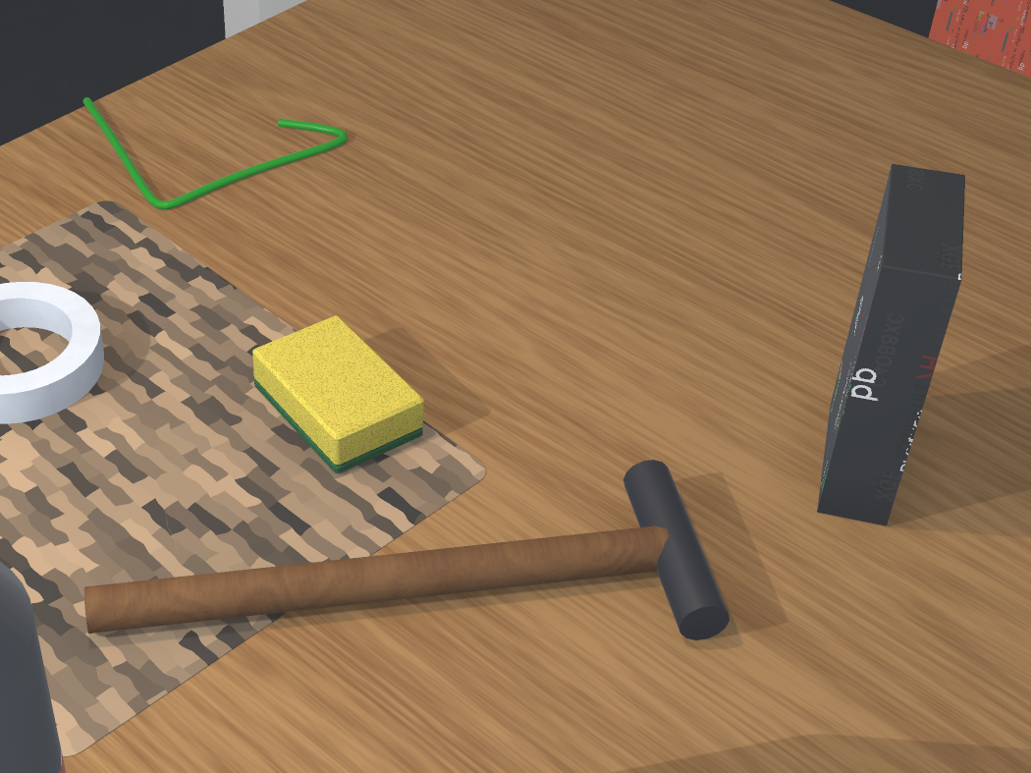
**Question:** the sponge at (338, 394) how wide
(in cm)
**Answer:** 6.9 cm

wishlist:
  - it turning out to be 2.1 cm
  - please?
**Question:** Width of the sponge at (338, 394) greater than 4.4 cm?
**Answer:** Yep

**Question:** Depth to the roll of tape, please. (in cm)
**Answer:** 96.9 cm

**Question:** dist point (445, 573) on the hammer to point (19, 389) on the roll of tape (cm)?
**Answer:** 28.9 cm

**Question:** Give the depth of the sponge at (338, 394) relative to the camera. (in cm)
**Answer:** 95.4 cm

